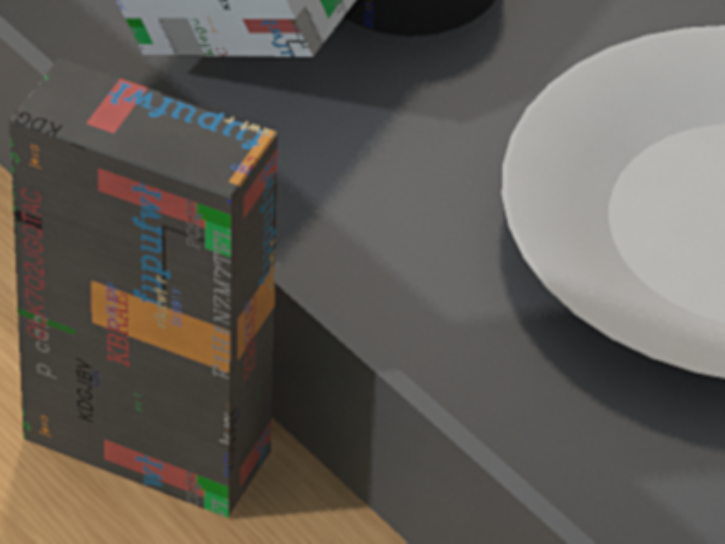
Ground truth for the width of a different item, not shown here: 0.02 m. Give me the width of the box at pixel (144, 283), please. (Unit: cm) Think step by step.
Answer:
Distance from the camera ≈ 134.3 cm
Endpoints: (17, 285), (274, 291)
Size in the image = √((274 - 17)² + (291 - 285)²) = 257 px
Focal length ≈ 3620 px
Real size = distance from the camera · size in the image / focal length = 134.3 · 257 / 3620 = 9.5 cm
